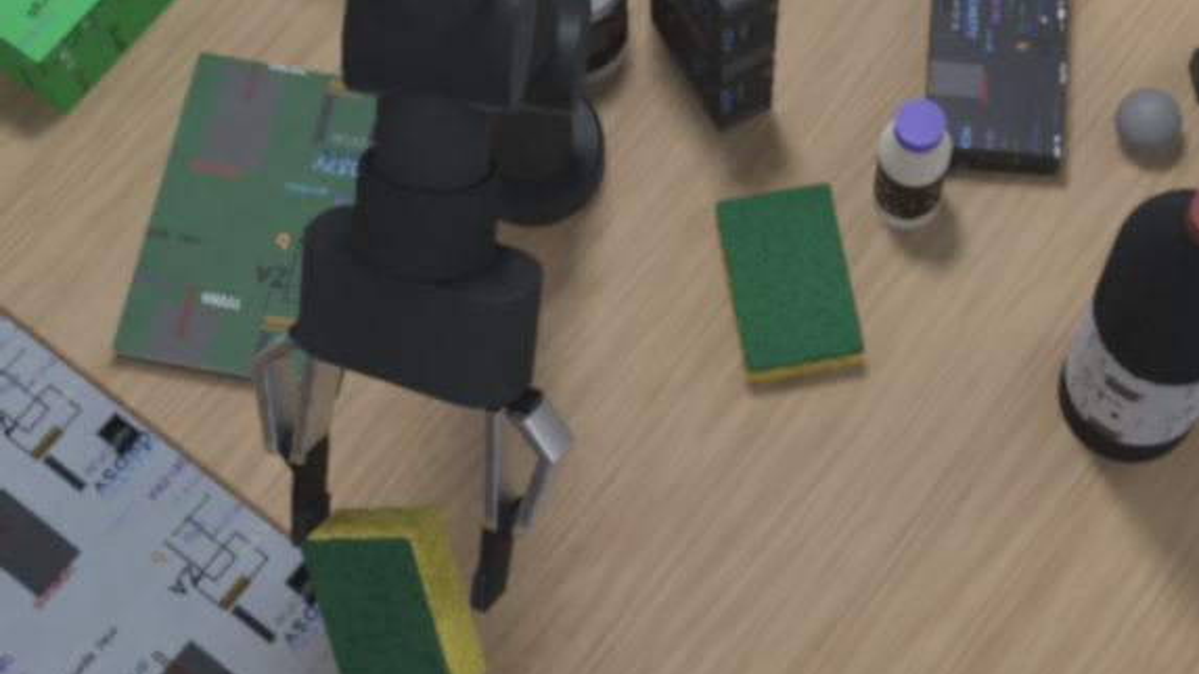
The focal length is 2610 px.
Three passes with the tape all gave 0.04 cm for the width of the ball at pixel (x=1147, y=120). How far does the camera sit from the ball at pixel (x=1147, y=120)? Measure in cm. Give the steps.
0.04 cm can't be right, so I'll go by the picture.
Real size ≈ 4.1 cm
Edge pixels: (1116, 121), (1181, 121)
Apparent size = 1181 - 1116 = 65 px
Distance from the camera = focal length * real size / apparent size = 2610 * 4.1 / 65 = 164.6 cm
